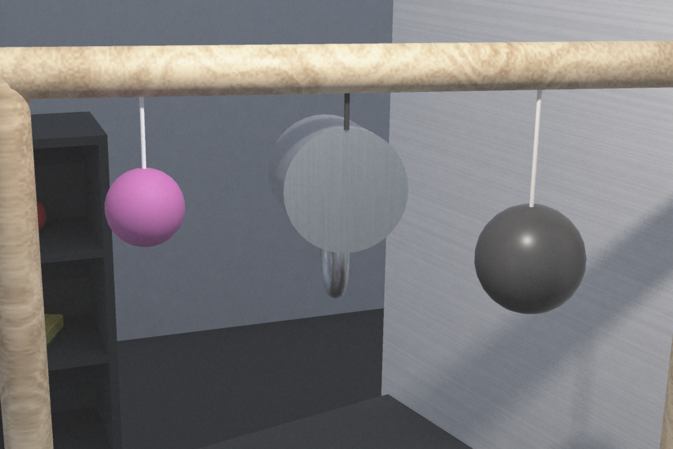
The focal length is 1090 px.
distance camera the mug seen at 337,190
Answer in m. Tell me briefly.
The camera is 0.605 m from the mug seen at 337,190.
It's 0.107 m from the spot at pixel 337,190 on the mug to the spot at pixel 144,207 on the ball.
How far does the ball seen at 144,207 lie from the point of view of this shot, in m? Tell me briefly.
Depth: 0.569 m.
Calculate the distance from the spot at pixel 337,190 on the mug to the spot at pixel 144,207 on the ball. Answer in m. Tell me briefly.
According to the information above, 0.107 m.
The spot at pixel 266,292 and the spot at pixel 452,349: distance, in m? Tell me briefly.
Straight line: 2.461 m.
